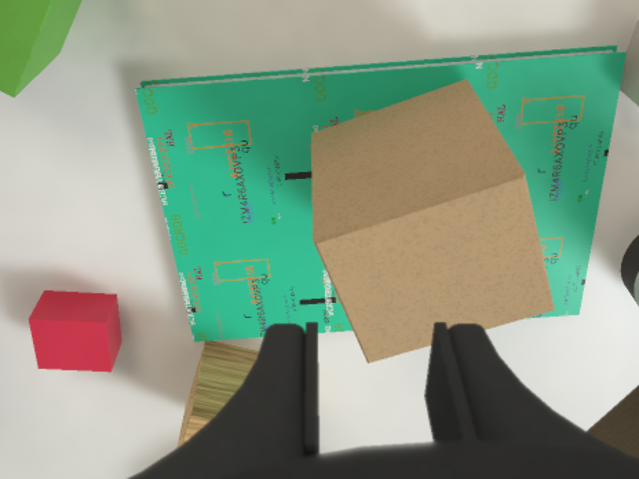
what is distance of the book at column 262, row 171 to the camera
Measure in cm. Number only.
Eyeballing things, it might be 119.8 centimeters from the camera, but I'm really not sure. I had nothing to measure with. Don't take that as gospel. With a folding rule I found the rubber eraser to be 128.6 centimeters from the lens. 26.3
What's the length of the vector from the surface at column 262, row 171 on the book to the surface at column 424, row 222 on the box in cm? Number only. 9.6
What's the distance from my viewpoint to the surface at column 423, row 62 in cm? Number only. 25
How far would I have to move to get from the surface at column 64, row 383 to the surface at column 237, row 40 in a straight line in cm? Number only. 19.8
